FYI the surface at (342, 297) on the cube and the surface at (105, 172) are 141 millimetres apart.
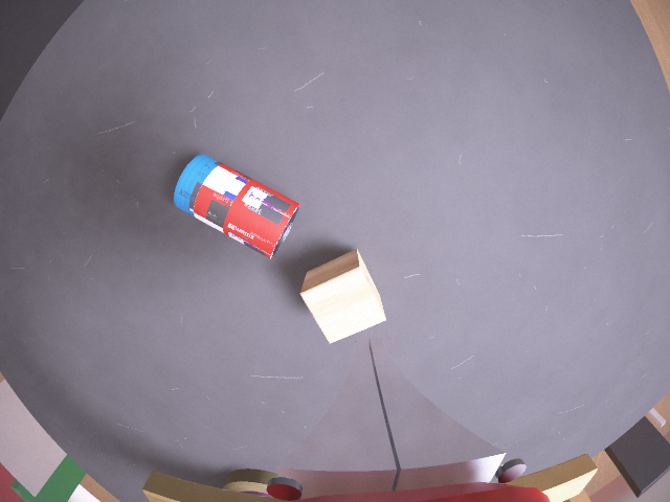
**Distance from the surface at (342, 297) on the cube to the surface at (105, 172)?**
141 millimetres

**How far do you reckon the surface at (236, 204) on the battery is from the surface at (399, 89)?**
83 millimetres

